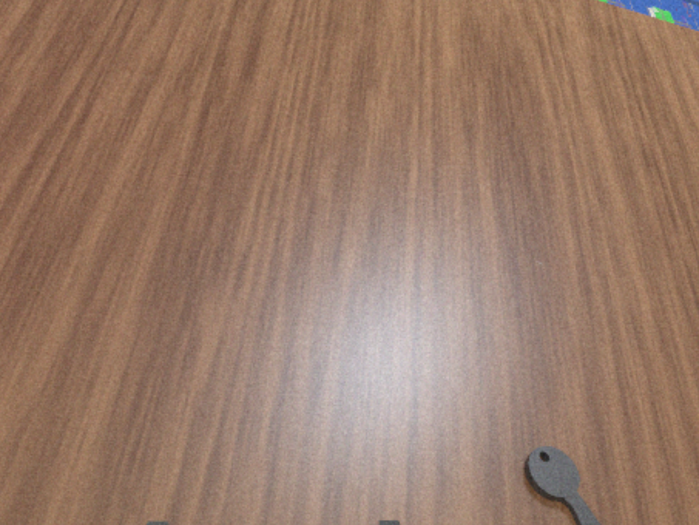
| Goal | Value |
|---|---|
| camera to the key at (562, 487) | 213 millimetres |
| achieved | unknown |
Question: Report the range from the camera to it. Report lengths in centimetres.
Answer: Roughly 27.2 centimeters

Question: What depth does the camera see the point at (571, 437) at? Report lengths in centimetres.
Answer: Roughly 29.1 centimeters

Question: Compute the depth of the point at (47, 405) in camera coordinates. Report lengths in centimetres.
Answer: Roughly 23.8 centimeters

